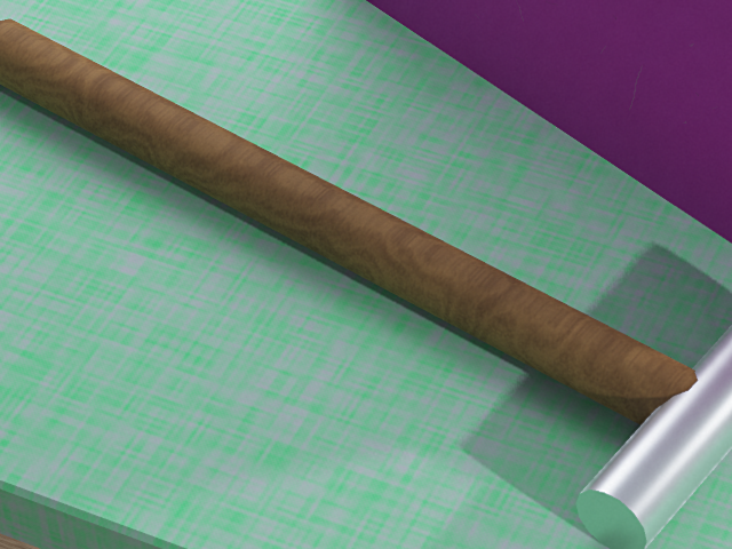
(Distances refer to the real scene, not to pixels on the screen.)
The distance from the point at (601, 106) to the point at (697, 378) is 0.137 metres.
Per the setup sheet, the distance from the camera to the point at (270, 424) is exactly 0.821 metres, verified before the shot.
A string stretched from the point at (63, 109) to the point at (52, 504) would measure 0.18 metres.
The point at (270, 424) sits 0.821 metres from the camera.
